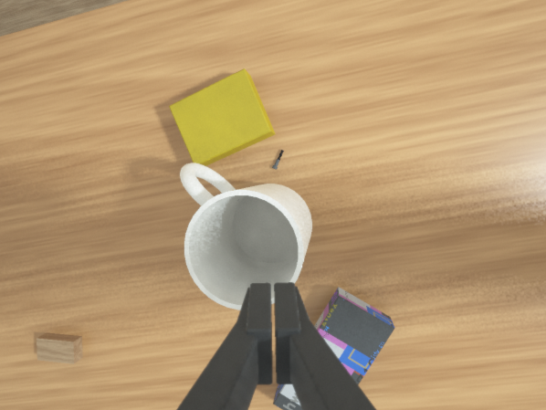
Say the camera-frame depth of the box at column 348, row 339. 30.7 centimetres
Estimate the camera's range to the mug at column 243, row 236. 33.4 centimetres
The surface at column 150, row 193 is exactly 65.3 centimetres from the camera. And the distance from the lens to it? 65.3 centimetres
